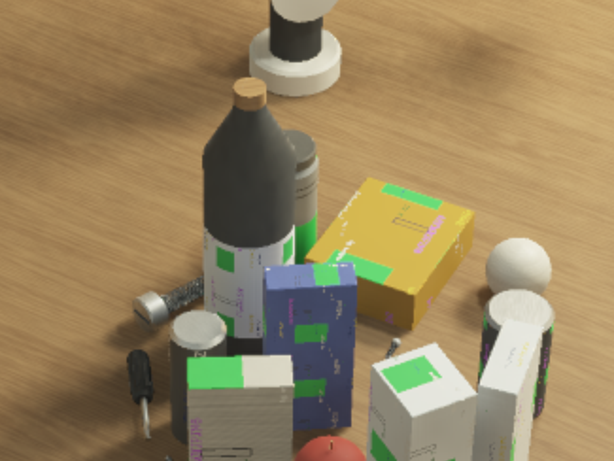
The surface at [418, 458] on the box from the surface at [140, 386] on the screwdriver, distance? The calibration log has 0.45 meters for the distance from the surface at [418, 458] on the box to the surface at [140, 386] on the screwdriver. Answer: 0.45 meters
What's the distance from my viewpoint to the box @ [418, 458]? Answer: Roughly 2.53 meters
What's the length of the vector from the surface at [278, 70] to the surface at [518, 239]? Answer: Roughly 0.52 meters
